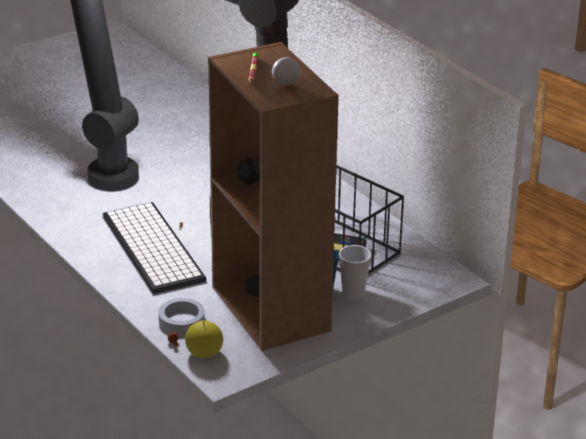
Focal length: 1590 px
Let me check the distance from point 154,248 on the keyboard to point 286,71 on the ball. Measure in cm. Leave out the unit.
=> 74
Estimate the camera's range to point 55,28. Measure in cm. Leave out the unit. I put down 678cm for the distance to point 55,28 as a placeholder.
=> 691
